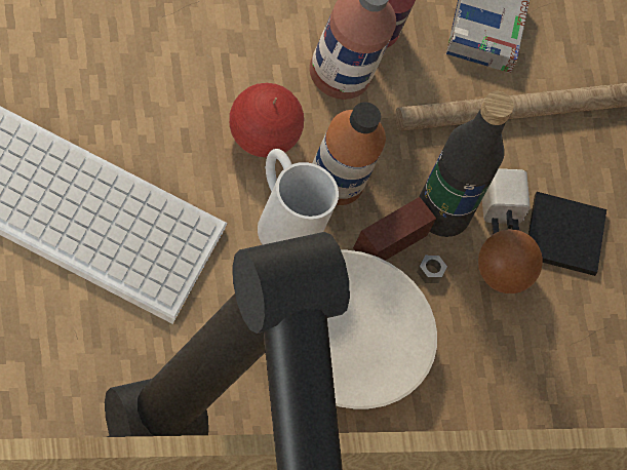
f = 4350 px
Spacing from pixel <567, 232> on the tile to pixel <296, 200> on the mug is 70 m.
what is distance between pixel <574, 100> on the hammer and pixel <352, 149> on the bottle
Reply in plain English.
approx 0.31 m
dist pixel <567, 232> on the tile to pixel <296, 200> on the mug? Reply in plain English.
About 0.29 m, going by the photo. Is 70 m a typo?
